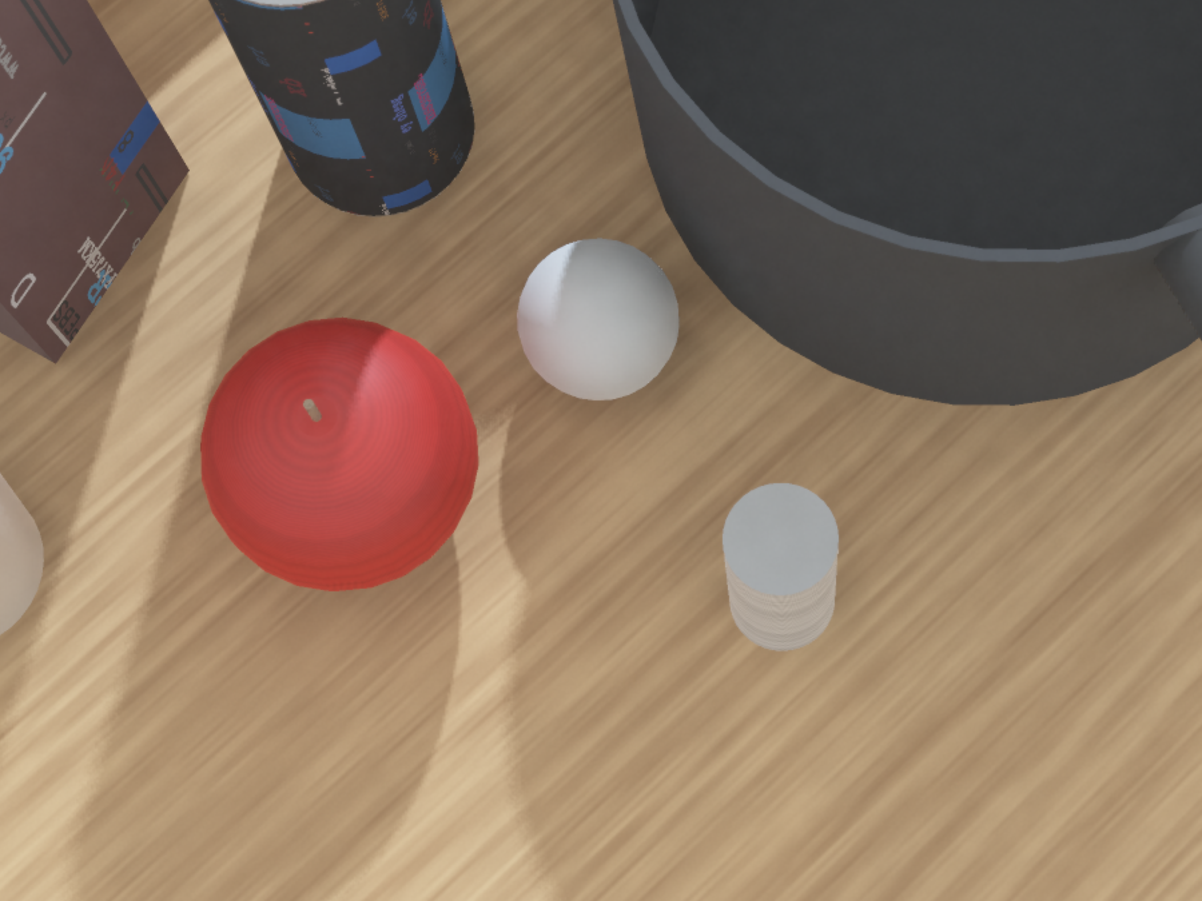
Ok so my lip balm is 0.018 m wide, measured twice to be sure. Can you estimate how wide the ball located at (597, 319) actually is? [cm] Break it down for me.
Depth ≈ 63.2 cm
Edges: (541, 262), (655, 376)
Apparent size = √((655 - 541)² + (376 - 262)²) = 161 px
Focal length ≈ 2420 px
Actual size = depth × apparent size / focal length = 63.2 × 161 / 2420 = 4.2 cm
